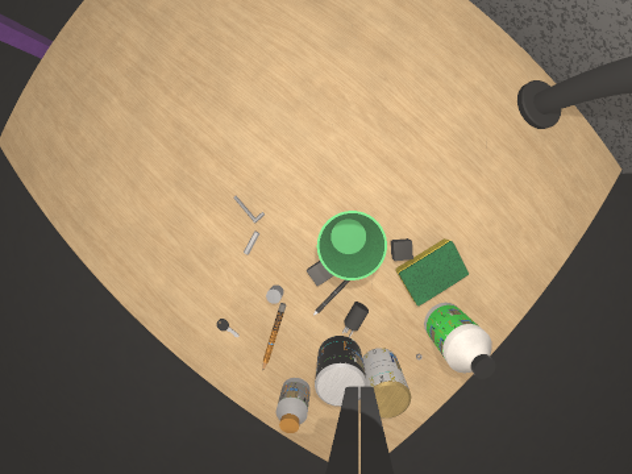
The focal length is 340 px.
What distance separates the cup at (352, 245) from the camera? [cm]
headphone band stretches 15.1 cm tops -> 53 cm
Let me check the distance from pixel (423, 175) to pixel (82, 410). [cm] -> 225.6 cm
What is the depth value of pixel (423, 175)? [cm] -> 51.6 cm
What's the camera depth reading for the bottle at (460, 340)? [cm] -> 40.5 cm
